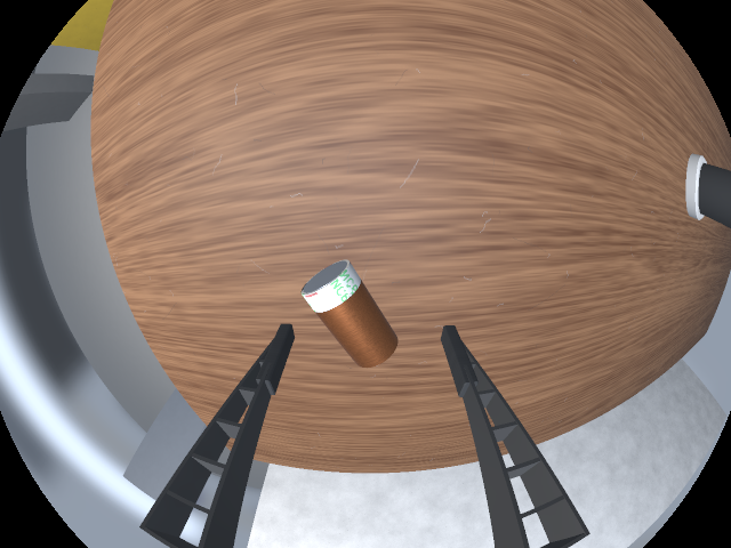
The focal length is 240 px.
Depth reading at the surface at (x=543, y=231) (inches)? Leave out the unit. 5.3
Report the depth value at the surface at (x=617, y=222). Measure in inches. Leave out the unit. 4.9
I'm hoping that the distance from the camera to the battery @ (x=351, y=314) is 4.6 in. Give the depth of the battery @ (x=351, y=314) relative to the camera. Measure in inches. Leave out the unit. 5
